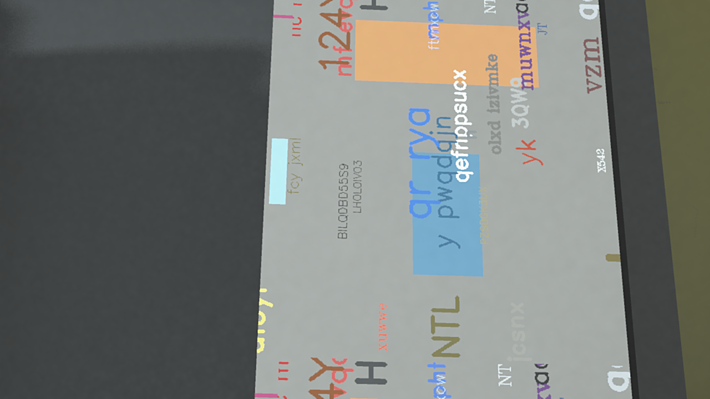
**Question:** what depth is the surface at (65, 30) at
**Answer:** It's about 414 millimeters away.

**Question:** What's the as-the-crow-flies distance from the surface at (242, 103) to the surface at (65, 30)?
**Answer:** The distance is about 72 millimeters.

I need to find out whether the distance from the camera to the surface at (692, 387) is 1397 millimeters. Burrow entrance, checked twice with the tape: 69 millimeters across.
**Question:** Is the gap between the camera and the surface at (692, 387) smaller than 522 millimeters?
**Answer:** yes

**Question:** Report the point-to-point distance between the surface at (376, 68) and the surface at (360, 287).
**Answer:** Around 42 millimeters.

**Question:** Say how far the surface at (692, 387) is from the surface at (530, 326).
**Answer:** Somewhere around 200 millimeters.

